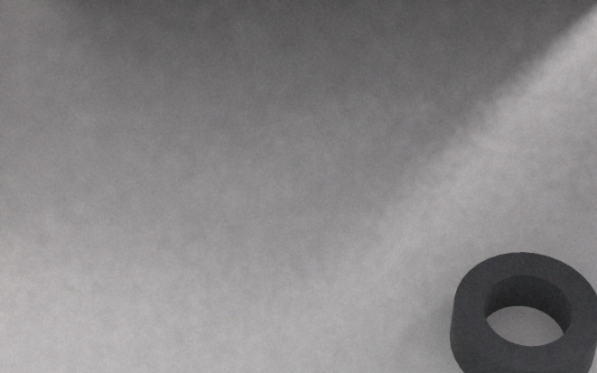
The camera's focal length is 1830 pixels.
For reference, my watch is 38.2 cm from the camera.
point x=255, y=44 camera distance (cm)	78.4
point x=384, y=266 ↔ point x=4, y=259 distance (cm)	14.6
